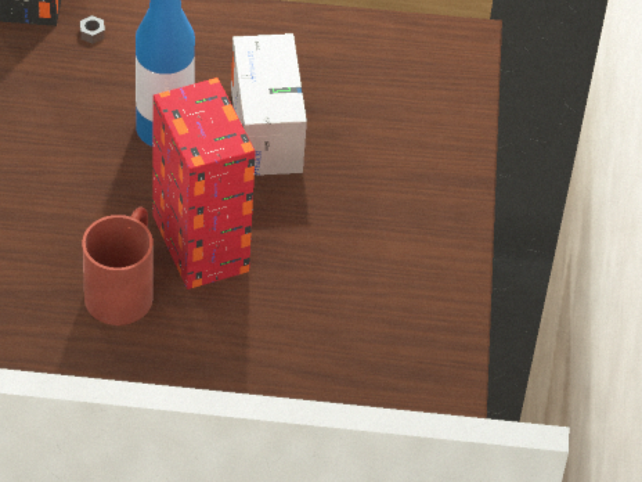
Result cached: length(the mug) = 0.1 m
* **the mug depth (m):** 2.1
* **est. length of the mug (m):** 0.1
